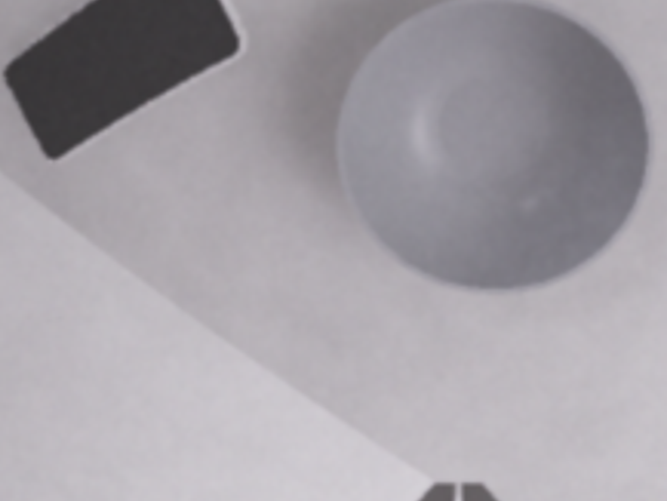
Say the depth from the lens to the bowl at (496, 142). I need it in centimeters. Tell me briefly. It's 32 centimetres away.
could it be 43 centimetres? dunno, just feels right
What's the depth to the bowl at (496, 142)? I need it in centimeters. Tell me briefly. The depth is 32 centimetres.
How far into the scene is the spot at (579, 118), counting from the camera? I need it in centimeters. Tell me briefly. Somewhere near 30 centimetres.
